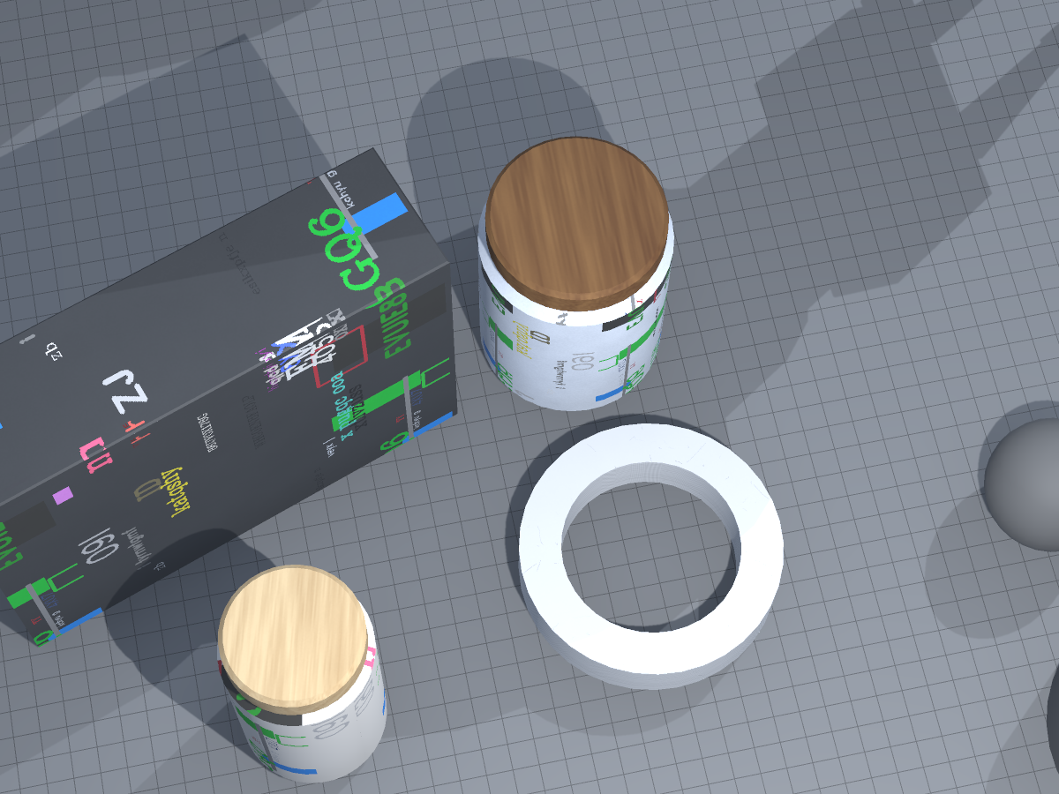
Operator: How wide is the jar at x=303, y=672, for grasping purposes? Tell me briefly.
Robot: Approximately 5.8 centimeters.
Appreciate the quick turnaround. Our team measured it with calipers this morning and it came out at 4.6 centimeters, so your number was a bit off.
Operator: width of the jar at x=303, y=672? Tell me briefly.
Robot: 4.6 centimeters
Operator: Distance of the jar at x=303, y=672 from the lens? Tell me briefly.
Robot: The camera is 68.4 centimeters from the jar at x=303, y=672.
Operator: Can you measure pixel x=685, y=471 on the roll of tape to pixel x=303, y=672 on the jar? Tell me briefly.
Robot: It comes to 17 centimeters.
